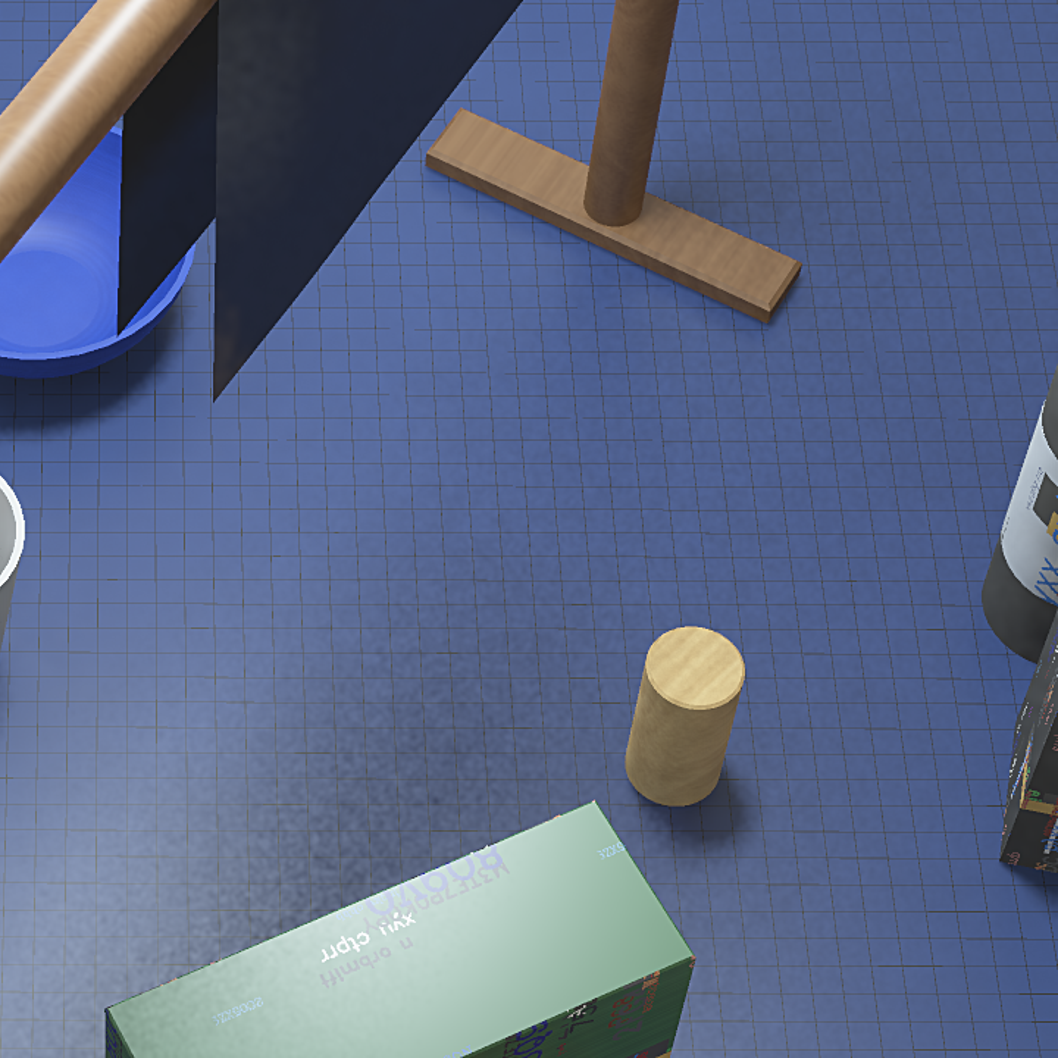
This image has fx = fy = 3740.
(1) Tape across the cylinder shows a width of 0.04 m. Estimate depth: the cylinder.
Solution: Approximately 1.55 m.
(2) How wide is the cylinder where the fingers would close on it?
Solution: 0.04 m.
